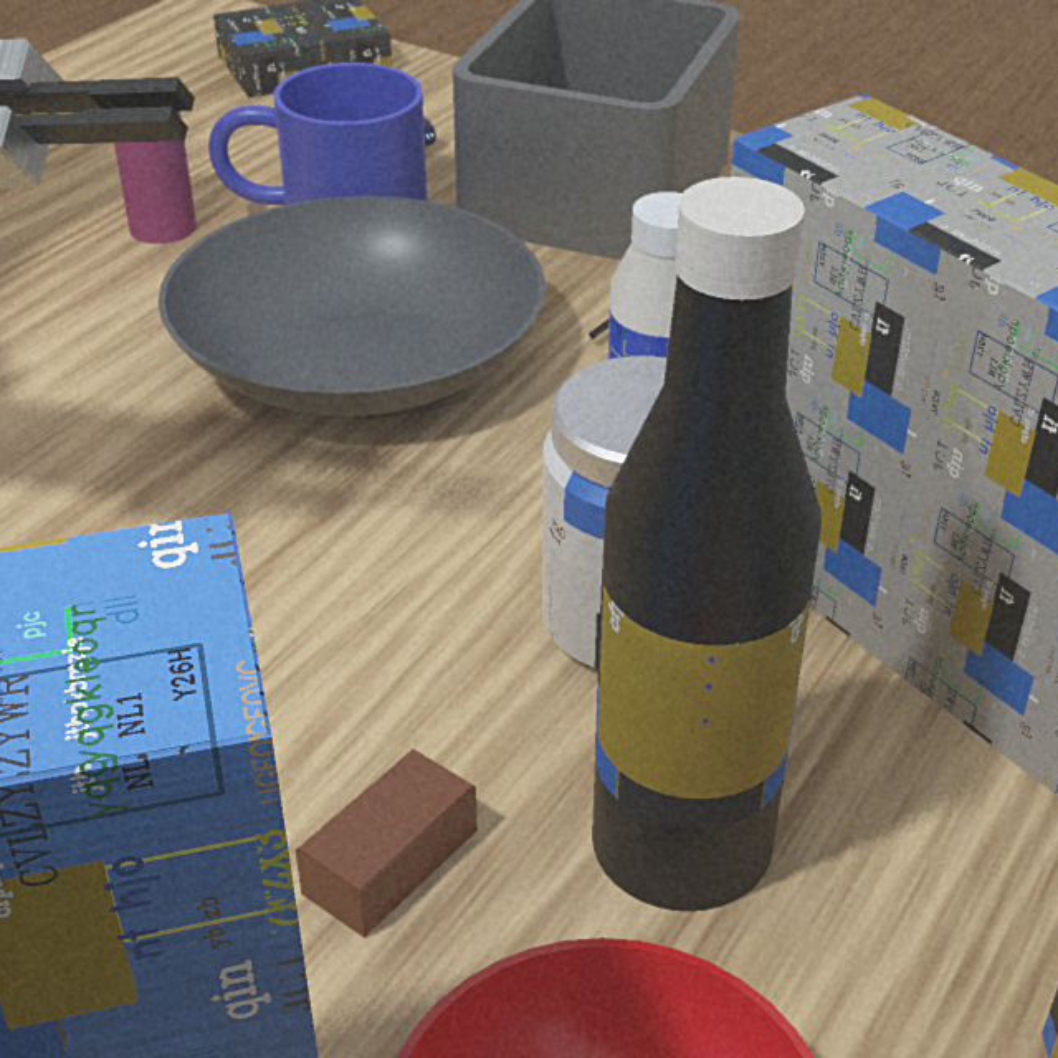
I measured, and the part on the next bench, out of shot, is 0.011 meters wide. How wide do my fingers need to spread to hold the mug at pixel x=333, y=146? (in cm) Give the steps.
Distance ≈ 80.1 cm
Opposite edges: (210, 136), (423, 131)
Apparent size = √((423 − 210)² + (136 − 131)²) = 213 px
Focal length ≈ 1590 px
True size = distance × apparent size / focal length = 80.1 × 213 / 1590 = 10.7 cm
